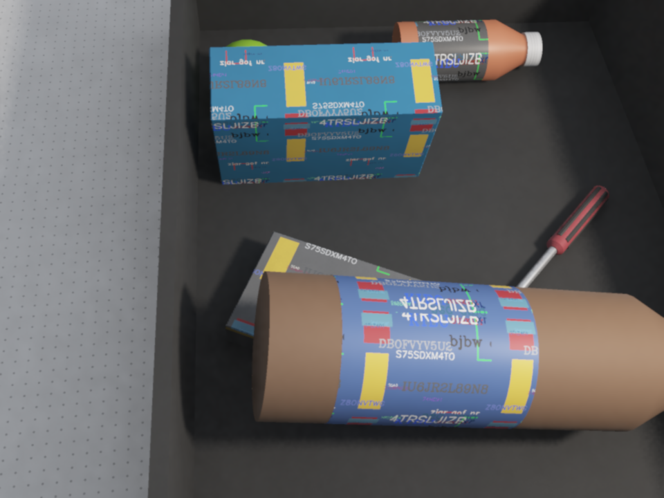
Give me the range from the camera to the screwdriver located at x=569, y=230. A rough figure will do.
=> It's roughly 61 centimetres from the lens.
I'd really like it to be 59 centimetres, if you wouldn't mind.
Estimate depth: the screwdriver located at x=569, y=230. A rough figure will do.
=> The screwdriver located at x=569, y=230 sits about 61 centimetres away.
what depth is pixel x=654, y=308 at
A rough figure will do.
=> The camera is 59 centimetres from pixel x=654, y=308.
